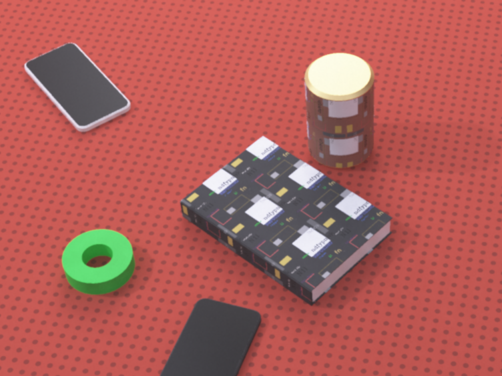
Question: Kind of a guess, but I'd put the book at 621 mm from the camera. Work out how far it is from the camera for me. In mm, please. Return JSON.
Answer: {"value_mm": 1258}

